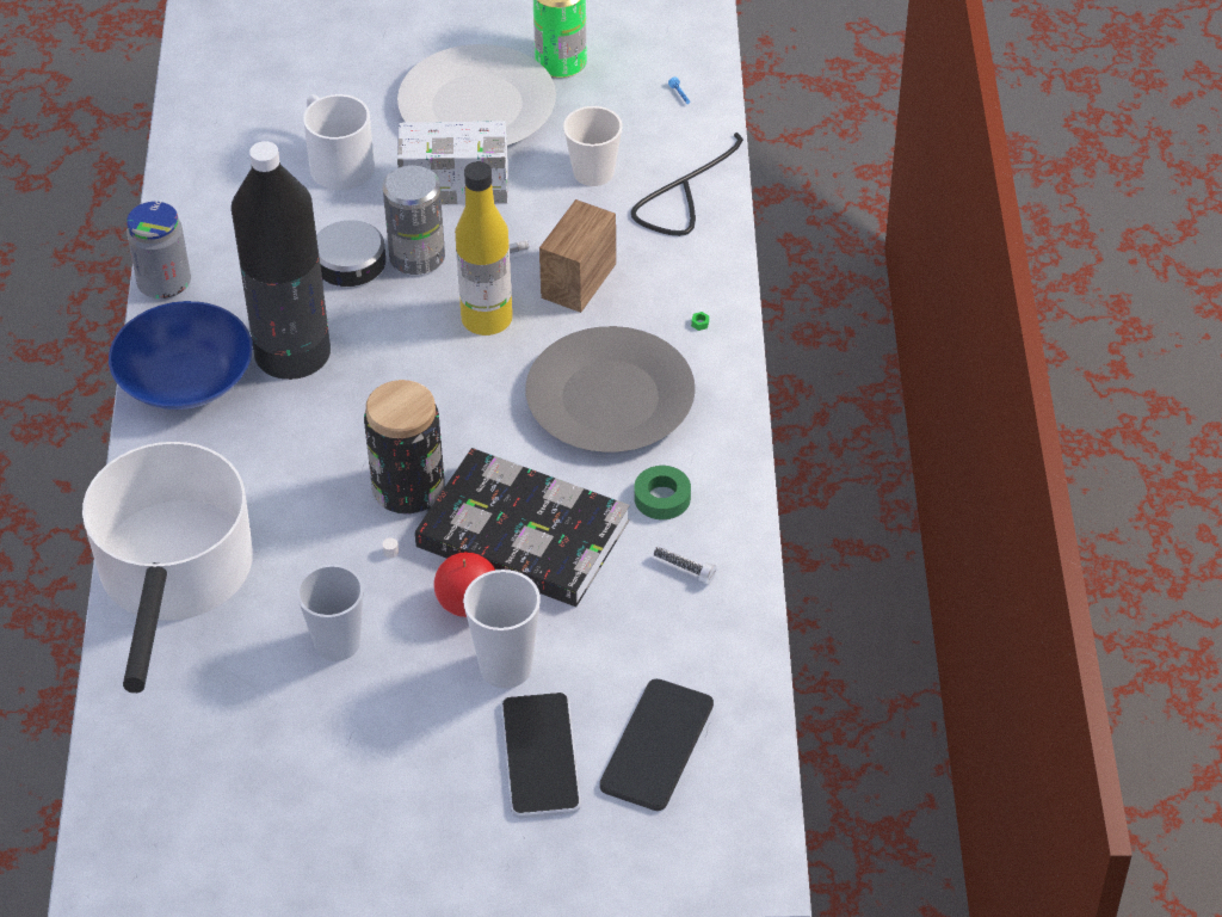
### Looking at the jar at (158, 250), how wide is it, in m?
0.06 m

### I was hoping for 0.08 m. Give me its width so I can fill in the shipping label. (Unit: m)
0.06 m

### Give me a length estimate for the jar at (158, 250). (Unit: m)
0.12 m

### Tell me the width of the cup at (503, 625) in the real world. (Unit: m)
0.07 m

